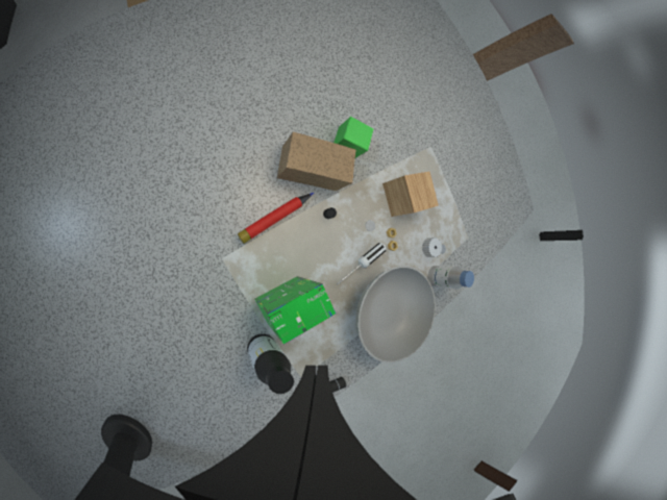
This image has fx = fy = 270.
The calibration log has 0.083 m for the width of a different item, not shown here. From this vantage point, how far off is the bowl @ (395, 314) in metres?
0.471
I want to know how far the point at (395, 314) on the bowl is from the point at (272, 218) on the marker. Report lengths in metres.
0.278
